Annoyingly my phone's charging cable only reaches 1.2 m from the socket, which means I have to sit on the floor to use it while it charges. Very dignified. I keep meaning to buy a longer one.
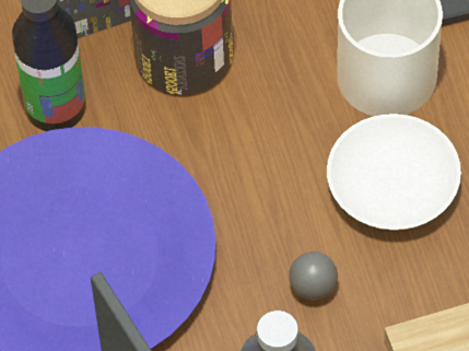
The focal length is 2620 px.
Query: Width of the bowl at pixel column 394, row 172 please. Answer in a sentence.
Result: The bowl at pixel column 394, row 172 measures 0.11 m across.
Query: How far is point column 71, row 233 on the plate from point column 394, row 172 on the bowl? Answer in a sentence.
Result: The direct distance between point column 71, row 233 on the plate and point column 394, row 172 on the bowl works out to 0.28 m.
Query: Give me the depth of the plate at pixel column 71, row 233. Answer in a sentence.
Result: Relative to the camera, the plate at pixel column 71, row 233 sits at a depth of 2.23 m.
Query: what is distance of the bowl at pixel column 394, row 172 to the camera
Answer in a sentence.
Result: The bowl at pixel column 394, row 172 is at a depth of 2.24 m.
